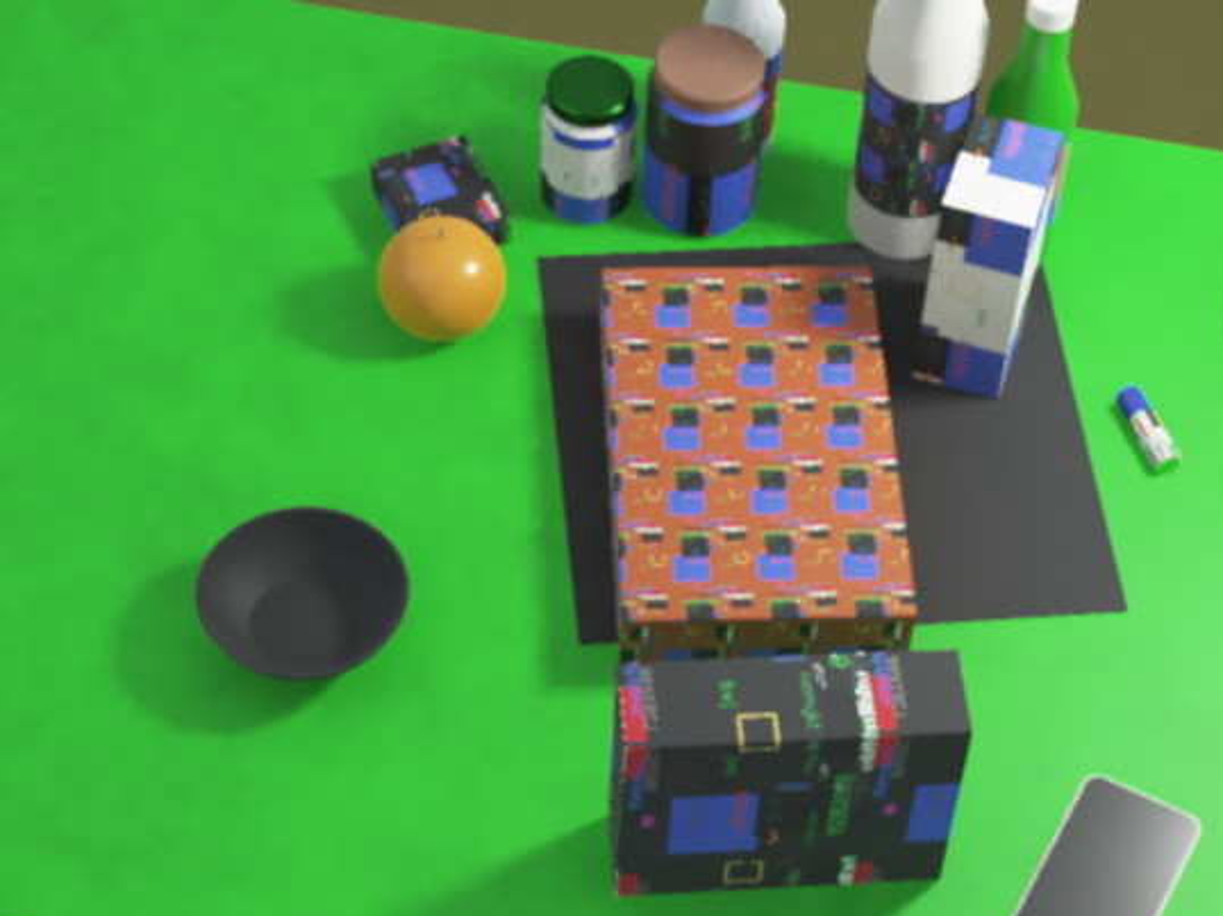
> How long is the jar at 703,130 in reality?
~0.15 m
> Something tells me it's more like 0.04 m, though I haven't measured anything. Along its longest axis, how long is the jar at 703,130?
~0.15 m
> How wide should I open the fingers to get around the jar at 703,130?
~0.08 m
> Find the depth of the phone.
~1.79 m
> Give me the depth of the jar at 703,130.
~2.02 m
